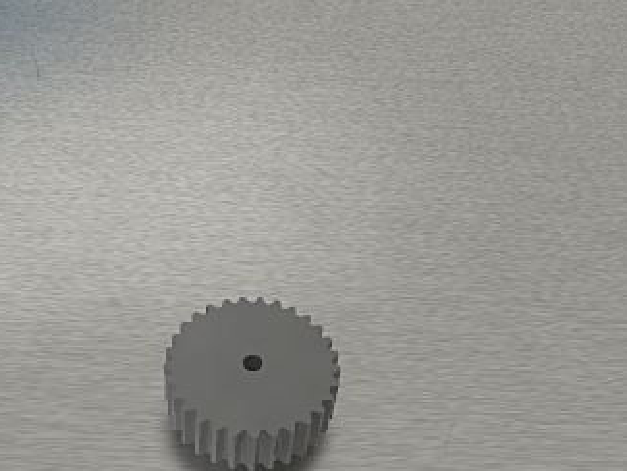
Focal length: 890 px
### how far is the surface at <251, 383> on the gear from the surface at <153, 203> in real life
The distance from the surface at <251, 383> on the gear to the surface at <153, 203> is 3.6 inches.

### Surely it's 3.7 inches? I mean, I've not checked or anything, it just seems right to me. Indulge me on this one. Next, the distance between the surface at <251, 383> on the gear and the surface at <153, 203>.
A straight line from the surface at <251, 383> on the gear to the surface at <153, 203> would be 3.6 inches long.

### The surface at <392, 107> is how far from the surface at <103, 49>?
Straight-line distance, the surface at <103, 49> to the surface at <392, 107>: 4.7 inches.

